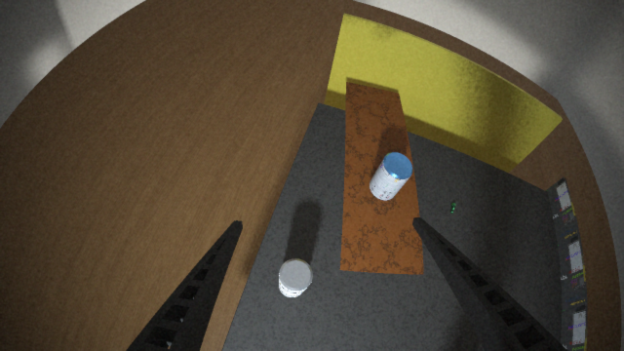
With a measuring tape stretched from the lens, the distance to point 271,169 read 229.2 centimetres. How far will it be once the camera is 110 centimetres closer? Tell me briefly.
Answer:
Going by the figure you gave, it's 119.2 centimetres.
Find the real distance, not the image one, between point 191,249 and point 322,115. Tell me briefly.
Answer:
In the real scene, point 191,249 and point 322,115 are separated by 151.2 centimetres, point to point.
